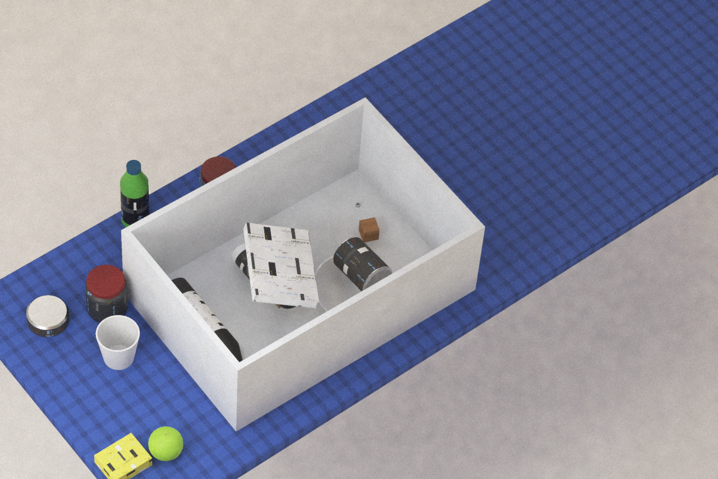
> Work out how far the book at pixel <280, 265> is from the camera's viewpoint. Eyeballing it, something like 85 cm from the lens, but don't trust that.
Close to 500 cm.
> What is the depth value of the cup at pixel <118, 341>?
Roughly 508 cm from the viewpoint.
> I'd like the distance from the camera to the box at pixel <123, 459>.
The box at pixel <123, 459> sits about 490 cm away.
